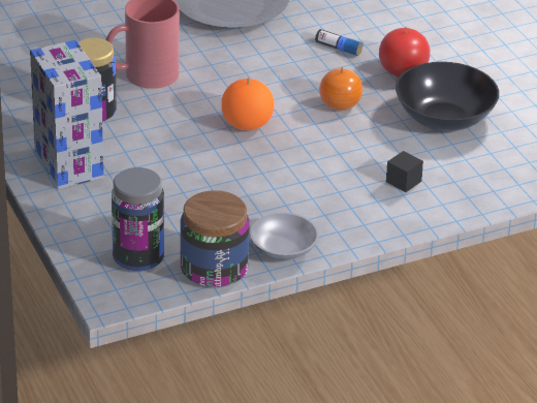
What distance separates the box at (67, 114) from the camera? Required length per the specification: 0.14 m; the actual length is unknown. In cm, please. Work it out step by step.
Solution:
Actual size ≈ 19.4 cm
Edge pixels: (64, 43), (71, 185)
Size in pixels = √((71 - 64)² + (185 - 43)²) = 142 px
Focal length ≈ 2110 px
Depth = focal length × actual size / size in pixels = 2110 × 19.4 / 142 = 288.3 cm
